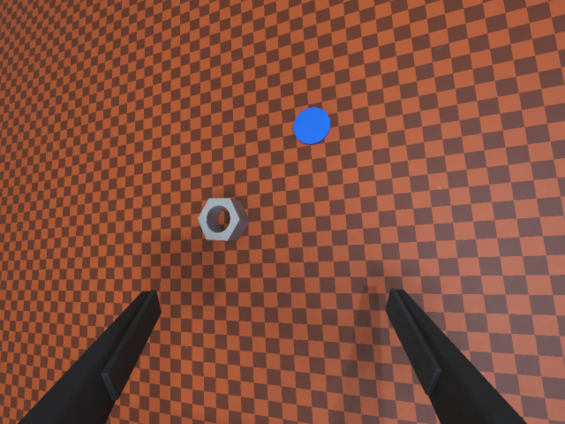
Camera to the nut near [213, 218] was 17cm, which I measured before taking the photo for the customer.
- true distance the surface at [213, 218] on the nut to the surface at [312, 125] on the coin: 8.3cm
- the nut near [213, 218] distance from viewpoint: 17cm
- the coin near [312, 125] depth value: 15.9cm
